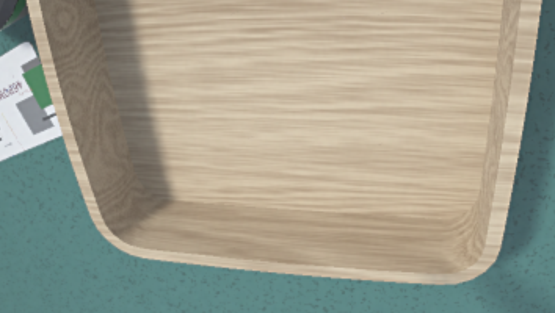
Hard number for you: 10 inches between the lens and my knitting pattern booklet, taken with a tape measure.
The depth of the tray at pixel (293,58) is 9 inches.
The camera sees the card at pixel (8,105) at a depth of 11 inches.
